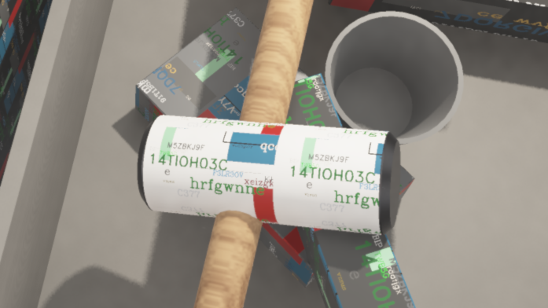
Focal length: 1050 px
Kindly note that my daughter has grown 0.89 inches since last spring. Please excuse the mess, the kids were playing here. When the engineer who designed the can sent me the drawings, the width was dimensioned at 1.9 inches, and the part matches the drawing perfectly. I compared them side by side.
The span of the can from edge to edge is 1.9 inches.
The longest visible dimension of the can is 5 inches.
